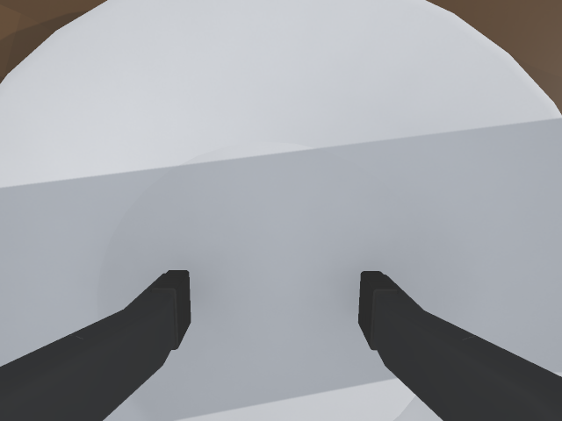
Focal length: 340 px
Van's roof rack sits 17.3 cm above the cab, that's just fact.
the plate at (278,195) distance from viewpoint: 13.4 cm
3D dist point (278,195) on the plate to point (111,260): 7.4 cm
